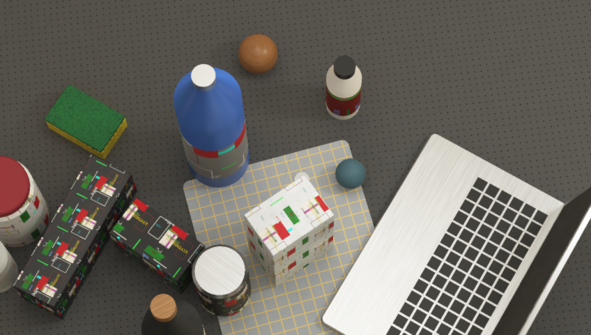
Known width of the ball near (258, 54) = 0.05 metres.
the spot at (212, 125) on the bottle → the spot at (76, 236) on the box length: 0.25 metres
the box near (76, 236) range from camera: 1.89 metres
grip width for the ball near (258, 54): 0.05 metres
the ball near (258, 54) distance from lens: 1.99 metres
